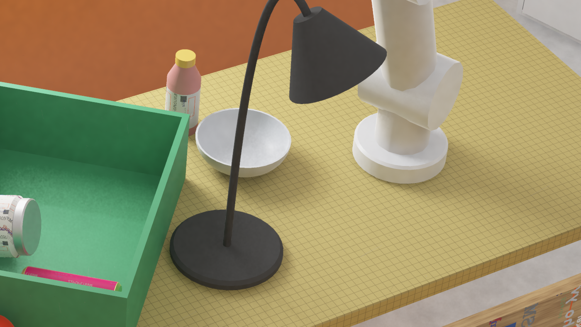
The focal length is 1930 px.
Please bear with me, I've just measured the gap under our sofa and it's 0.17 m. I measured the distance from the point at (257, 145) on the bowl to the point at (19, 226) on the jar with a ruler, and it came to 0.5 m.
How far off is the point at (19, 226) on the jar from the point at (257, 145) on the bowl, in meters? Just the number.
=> 0.5
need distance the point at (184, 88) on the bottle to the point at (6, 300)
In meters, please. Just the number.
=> 0.52
